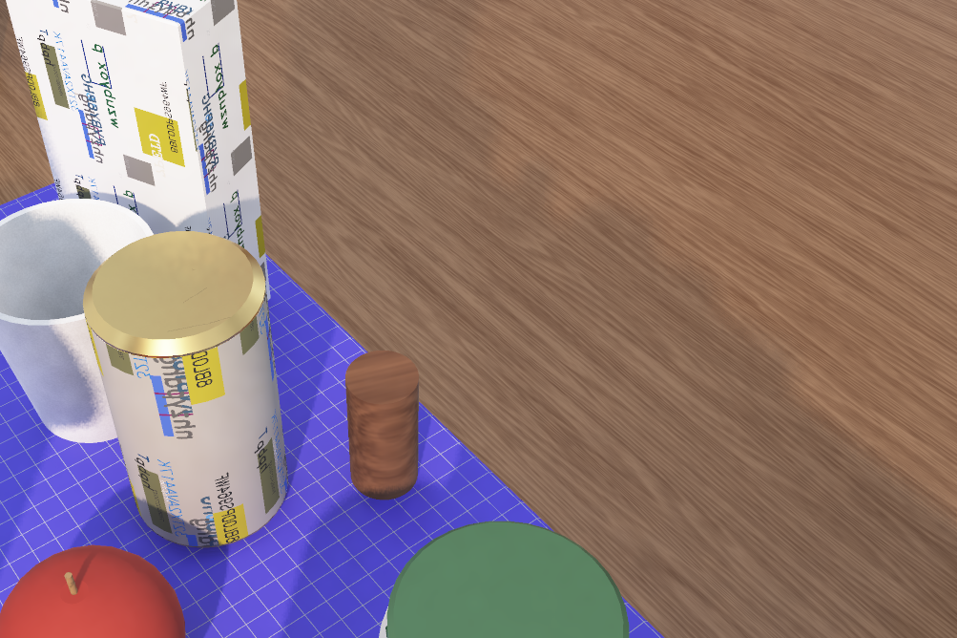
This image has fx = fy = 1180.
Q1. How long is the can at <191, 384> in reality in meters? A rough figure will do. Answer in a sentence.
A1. The overall length of the can at <191, 384> works out to 0.13 m.

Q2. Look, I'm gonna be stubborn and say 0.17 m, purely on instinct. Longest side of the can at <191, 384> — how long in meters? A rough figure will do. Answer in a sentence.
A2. Along its longest axis, the can at <191, 384> measures 0.13 m.

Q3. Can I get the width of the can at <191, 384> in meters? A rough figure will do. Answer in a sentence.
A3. Edge to edge, the can at <191, 384> spans 0.06 m.

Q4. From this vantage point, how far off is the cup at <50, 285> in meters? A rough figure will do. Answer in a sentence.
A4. The cup at <50, 285> has a depth from the camera of 0.54 m.

